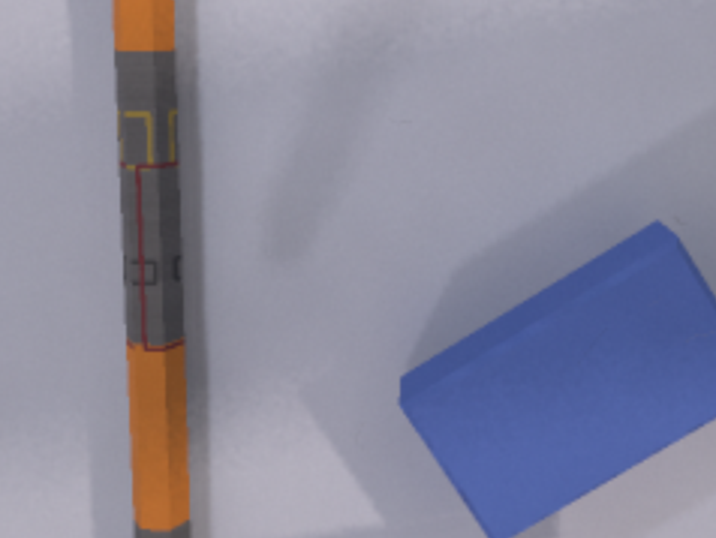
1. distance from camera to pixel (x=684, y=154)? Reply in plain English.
Looks like 0.159 m.
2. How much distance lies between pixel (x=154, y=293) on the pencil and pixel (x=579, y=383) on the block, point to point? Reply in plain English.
~0.063 m
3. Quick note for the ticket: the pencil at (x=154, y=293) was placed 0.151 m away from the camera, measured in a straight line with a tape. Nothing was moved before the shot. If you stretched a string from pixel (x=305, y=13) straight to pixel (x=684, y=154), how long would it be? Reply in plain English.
Straight line: 0.057 m.
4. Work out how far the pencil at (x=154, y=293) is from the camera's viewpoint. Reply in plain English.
The depth is 0.151 m.
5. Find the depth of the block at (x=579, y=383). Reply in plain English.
That's 0.144 m.
